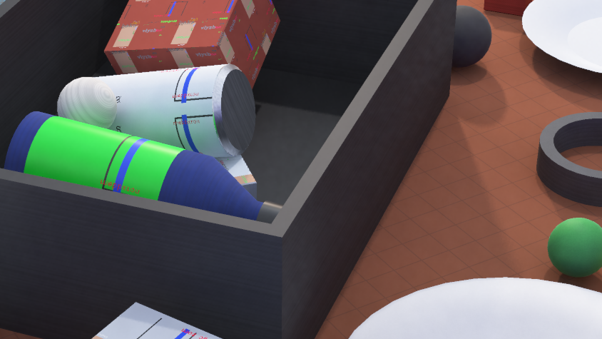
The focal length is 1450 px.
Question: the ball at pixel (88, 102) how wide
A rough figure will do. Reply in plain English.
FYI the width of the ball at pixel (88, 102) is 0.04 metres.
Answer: It's 0.04 metres.

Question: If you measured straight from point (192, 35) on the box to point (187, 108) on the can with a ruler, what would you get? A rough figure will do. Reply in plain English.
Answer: 0.09 metres

